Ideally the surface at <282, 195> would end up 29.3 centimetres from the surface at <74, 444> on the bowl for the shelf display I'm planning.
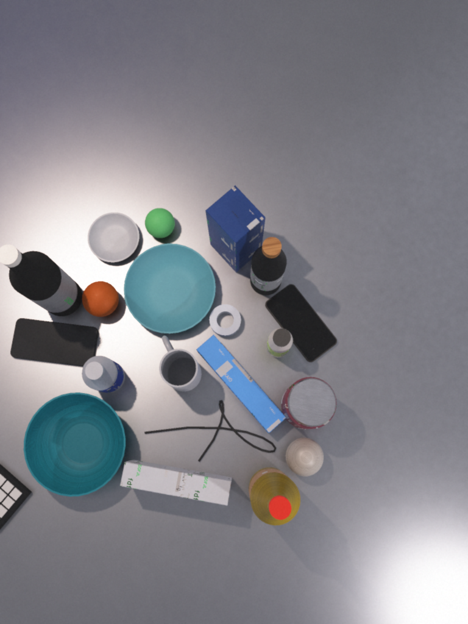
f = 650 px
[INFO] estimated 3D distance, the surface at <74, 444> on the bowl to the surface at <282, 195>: 61.3 centimetres.
